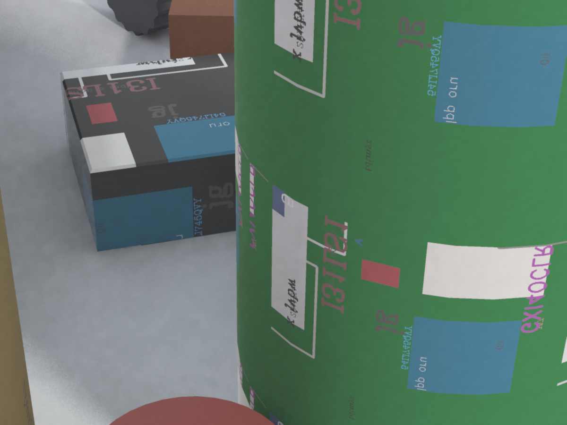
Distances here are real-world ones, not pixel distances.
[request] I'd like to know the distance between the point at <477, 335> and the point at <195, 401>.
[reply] Approximately 6.4 cm.
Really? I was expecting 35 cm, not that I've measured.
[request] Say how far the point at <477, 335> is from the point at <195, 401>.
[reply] Approximately 6.4 cm.
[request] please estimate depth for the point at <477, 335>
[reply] Approximately 19.6 cm.
